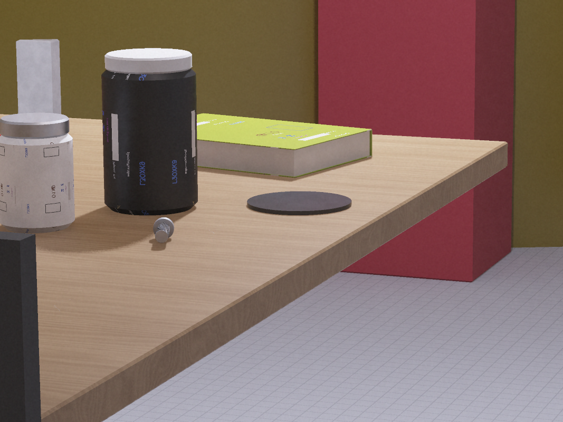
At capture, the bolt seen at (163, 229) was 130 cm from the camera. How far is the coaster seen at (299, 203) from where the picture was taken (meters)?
The camera is 1.42 m from the coaster seen at (299, 203).
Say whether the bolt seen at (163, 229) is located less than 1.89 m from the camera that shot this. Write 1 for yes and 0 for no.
1
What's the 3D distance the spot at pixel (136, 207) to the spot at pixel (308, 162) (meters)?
I get 0.2 m.
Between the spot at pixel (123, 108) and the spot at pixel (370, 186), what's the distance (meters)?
It comes to 0.21 m.
